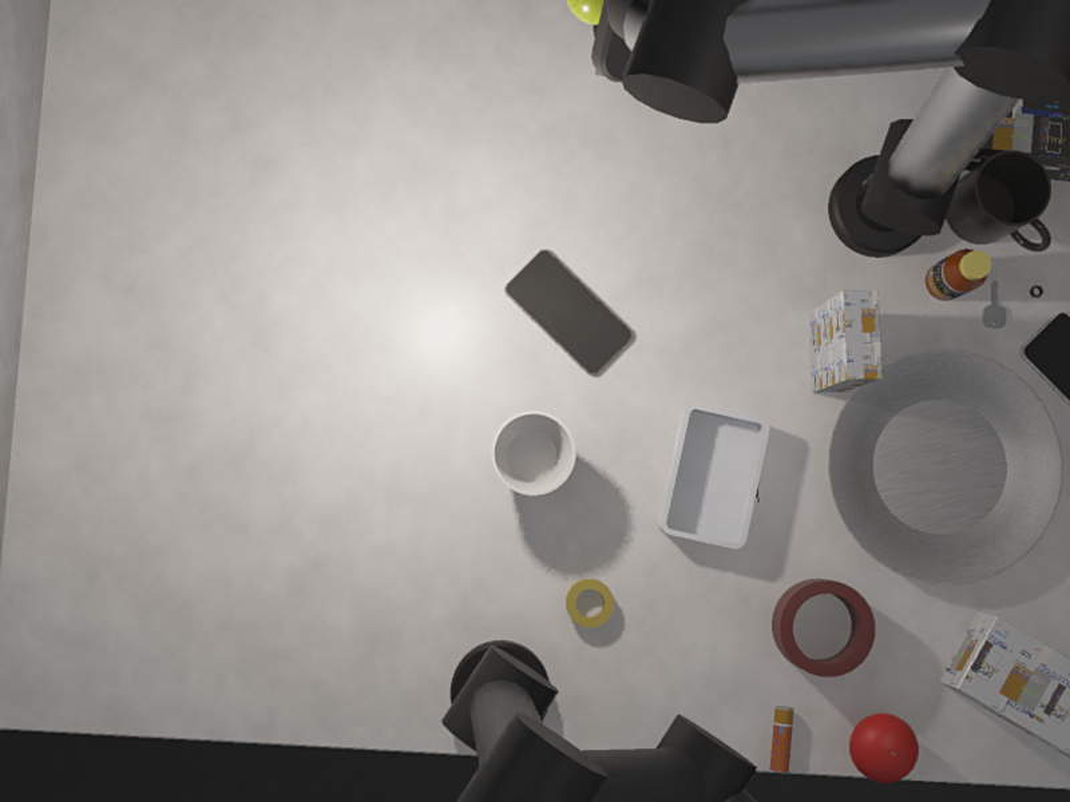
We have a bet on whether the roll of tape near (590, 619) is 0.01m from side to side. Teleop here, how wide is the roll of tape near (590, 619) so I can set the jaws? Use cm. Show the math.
Depth ≈ 156.9 cm
Edge pixels: (566, 603), (613, 603)
Size in pixels = 613 - 566 = 47 px
Focal length ≈ 1420 px
Physical size = depth · size in pixels / focal length = 156.9 · 47 / 1420 = 5.2 cm
